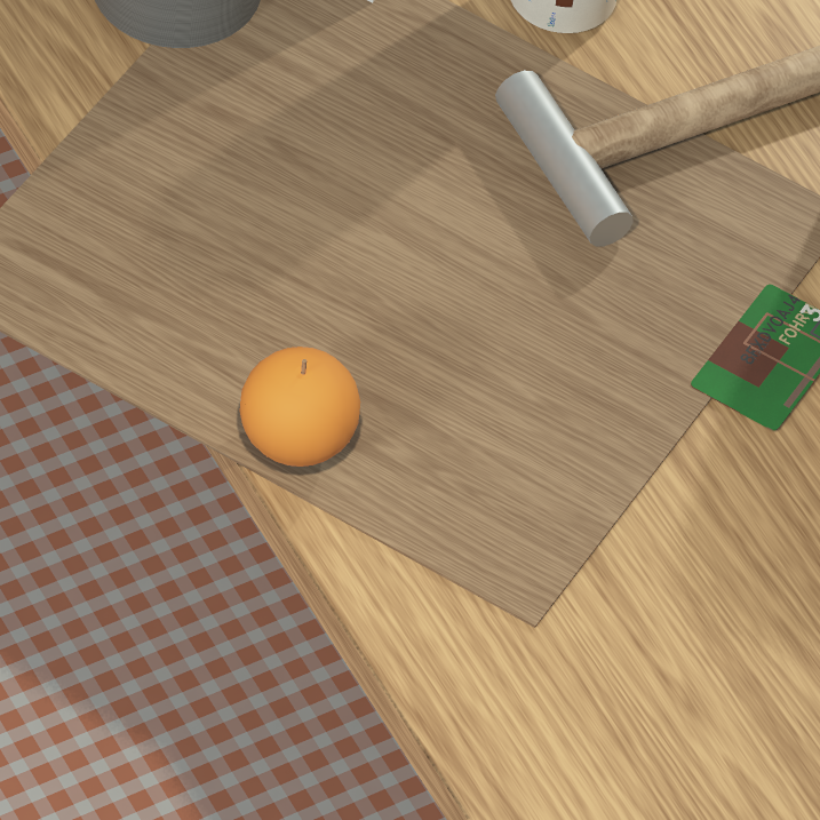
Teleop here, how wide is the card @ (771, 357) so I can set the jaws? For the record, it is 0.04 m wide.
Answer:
0.04 m.
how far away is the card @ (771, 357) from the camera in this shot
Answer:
2.1 m.
